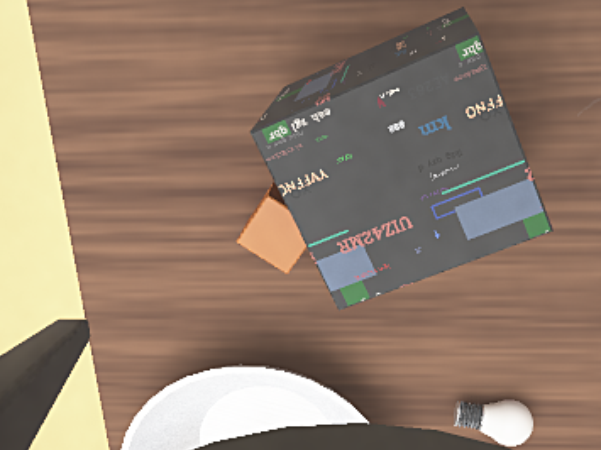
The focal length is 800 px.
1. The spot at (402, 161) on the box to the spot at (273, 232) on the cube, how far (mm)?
The distance is about 86mm.
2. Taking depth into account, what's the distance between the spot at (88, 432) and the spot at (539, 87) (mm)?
That's roughly 1132mm.
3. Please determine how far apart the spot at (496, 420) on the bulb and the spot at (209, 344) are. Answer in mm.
Looks like 137mm.
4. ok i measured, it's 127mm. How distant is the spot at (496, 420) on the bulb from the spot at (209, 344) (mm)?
Using the given value, 127mm.
